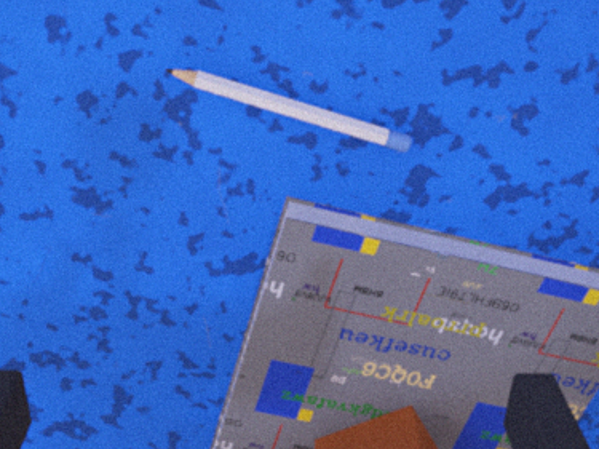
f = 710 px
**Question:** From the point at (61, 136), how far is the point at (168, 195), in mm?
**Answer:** 51

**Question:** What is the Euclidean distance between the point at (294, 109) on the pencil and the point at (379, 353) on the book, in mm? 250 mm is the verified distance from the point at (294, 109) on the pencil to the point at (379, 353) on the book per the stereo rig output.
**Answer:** 250

